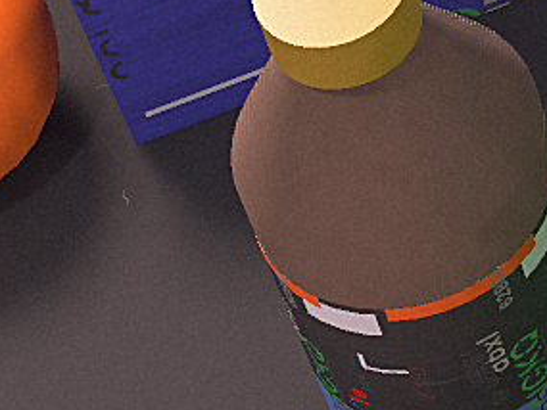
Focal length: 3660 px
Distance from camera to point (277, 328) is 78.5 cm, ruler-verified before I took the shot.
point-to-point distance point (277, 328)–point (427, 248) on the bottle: 13 cm.
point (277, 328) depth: 78.5 cm.
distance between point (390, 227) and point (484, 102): 2.8 cm.
